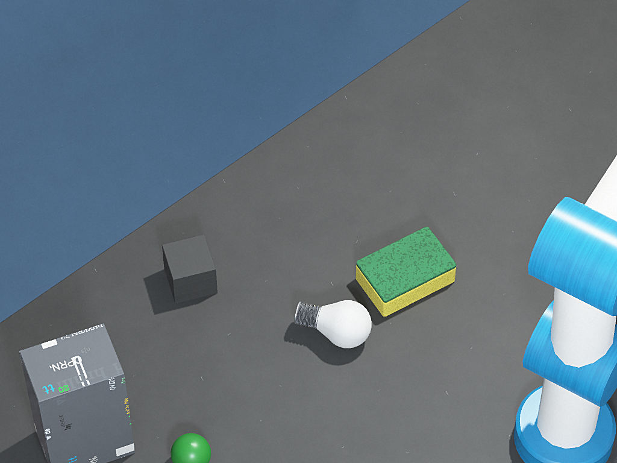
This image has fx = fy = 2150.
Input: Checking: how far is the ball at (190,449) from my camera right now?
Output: 2.25 meters or so.
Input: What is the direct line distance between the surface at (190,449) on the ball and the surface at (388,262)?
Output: roughly 0.32 meters
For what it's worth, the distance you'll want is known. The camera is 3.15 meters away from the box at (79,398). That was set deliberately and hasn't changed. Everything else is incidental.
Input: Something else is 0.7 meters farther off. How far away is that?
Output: Going by the figure you gave, it's 3.85 meters.
